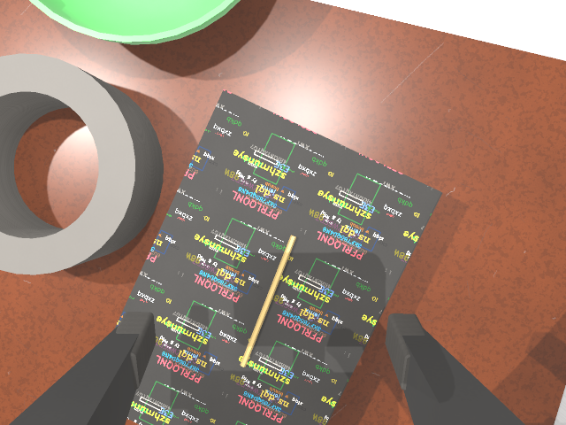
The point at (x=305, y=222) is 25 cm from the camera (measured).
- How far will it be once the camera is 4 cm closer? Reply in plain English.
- Going by the figure you gave, it's 21 cm.
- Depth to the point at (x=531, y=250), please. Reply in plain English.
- The depth is 27.8 cm.
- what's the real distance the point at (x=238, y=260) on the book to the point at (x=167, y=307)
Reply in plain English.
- Straight line: 4.7 cm.
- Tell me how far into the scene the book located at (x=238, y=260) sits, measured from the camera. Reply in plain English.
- It's 25.3 cm away.
